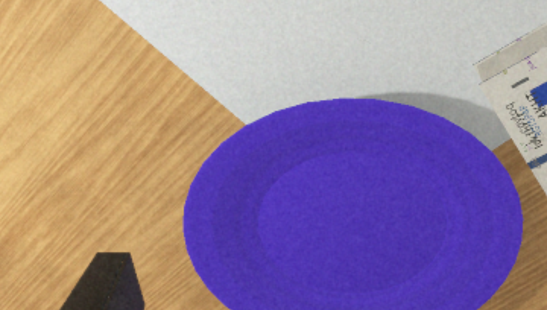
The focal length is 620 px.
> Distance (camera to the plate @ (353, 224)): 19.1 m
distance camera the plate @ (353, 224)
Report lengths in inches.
That 19.1 m doesn't fit this picture. I'd estimate 19.1 inches.
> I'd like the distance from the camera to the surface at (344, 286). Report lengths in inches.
I'd estimate 20.8 inches.
